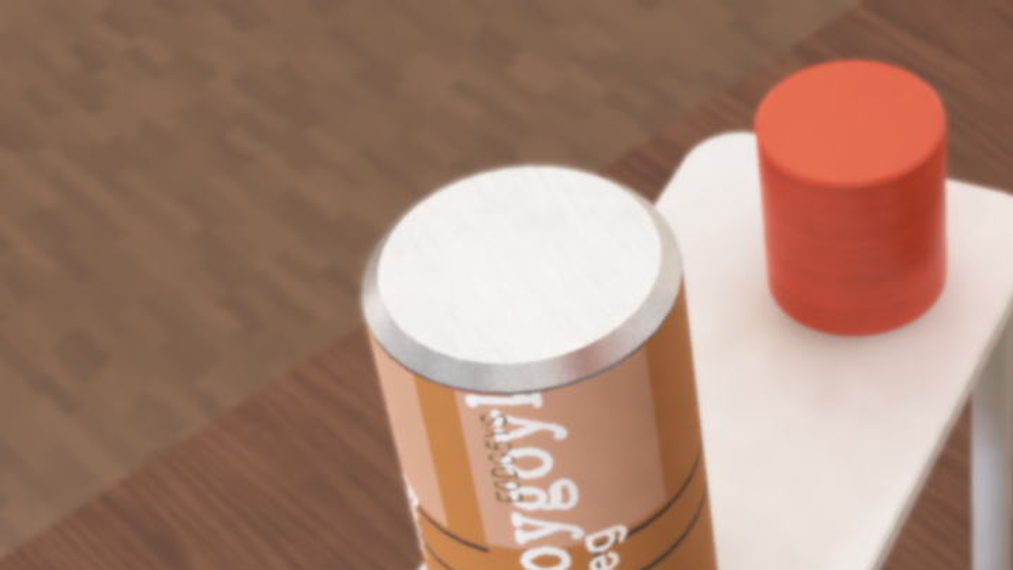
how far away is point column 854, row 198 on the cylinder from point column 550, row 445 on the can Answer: 6 inches
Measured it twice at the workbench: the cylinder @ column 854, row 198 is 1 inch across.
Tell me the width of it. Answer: 1 inch
